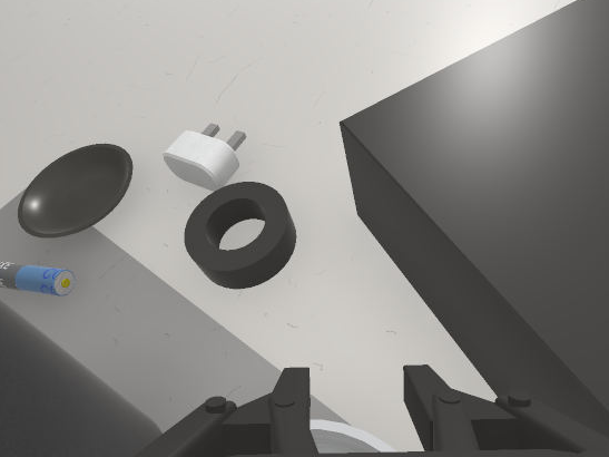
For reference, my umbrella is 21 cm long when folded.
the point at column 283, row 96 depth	30 cm.
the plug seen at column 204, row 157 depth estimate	25 cm.
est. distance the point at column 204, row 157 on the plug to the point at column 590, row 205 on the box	19 cm.
